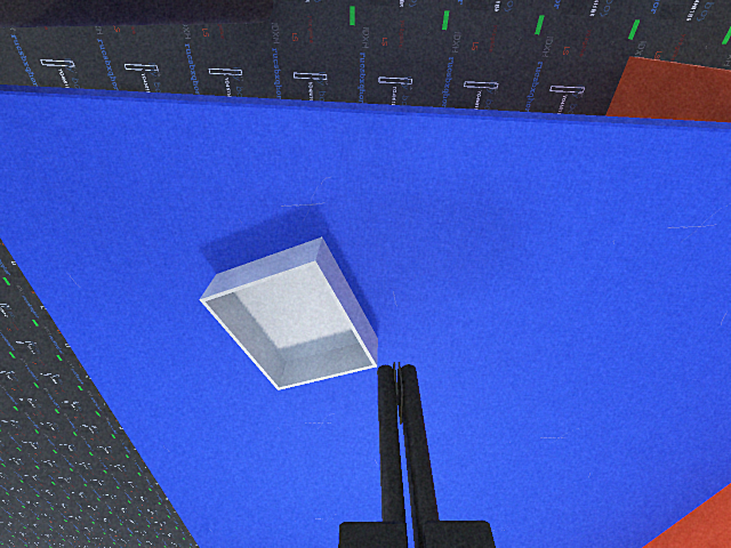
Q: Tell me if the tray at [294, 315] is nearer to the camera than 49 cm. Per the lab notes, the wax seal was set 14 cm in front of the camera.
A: Yep.
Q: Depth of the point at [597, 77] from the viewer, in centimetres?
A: That's 87 cm.
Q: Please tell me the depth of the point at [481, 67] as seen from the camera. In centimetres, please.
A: Maybe 87 cm.
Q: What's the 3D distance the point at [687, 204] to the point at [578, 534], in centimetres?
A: Just about 72 cm.
